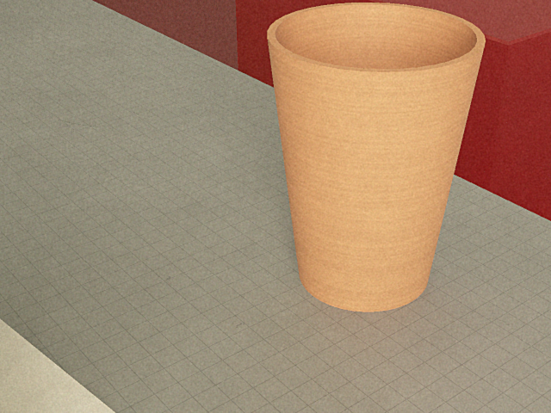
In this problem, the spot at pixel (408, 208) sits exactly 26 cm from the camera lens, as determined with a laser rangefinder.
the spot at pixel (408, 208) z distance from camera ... 26 cm
